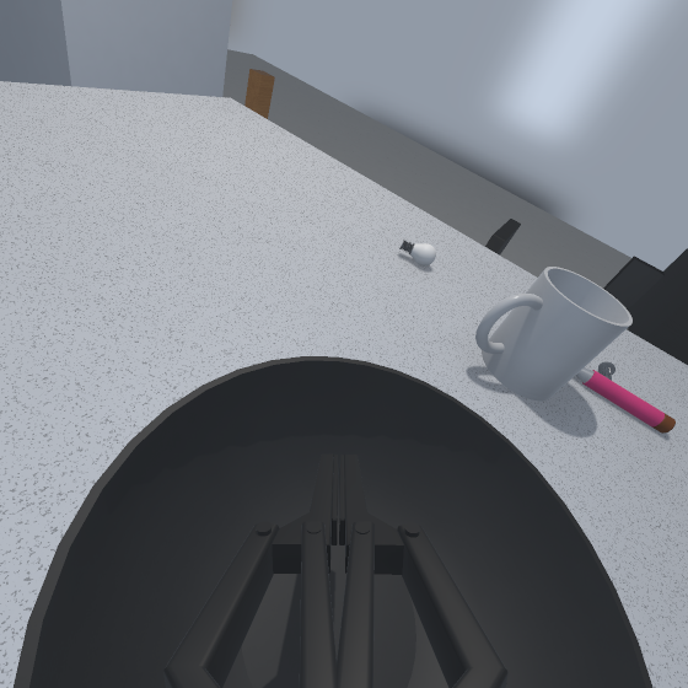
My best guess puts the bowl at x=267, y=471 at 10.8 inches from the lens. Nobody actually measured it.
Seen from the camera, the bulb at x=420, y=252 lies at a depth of 17.2 inches.
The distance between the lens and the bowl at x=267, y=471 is 7.5 inches.
